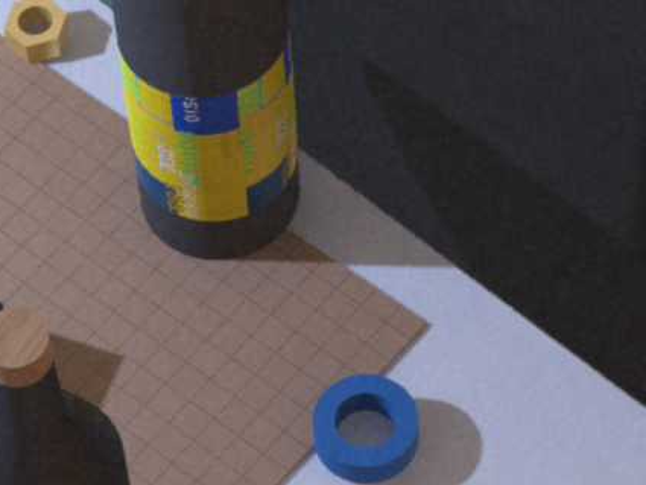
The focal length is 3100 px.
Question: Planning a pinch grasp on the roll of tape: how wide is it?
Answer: Maybe 0.05 m.

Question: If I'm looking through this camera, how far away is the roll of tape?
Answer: Roughly 1.62 m from the viewpoint.

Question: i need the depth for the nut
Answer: 1.75 m from the camera.

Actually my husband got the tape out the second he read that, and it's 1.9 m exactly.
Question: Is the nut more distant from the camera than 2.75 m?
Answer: No.

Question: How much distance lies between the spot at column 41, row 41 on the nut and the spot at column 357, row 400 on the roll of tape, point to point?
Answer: 0.32 m

